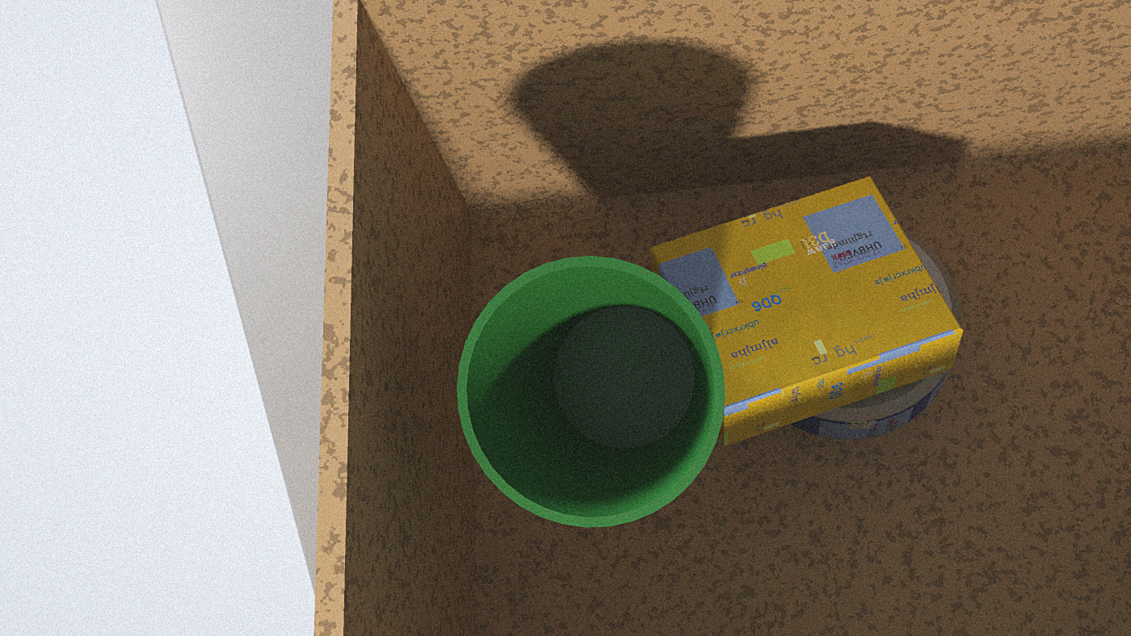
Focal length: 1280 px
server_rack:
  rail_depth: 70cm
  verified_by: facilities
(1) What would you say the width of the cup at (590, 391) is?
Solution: About 7.9cm
